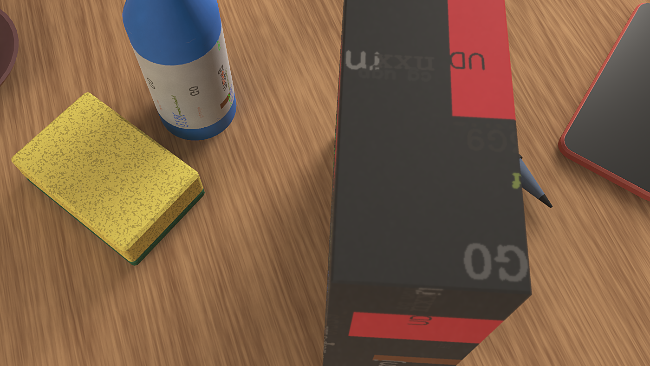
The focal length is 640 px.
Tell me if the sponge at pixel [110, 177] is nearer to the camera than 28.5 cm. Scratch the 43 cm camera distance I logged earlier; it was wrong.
No.
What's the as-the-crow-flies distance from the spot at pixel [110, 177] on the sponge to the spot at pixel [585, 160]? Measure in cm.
roughly 30.6 cm
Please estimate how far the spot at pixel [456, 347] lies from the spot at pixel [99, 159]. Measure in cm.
Roughly 24.9 cm.
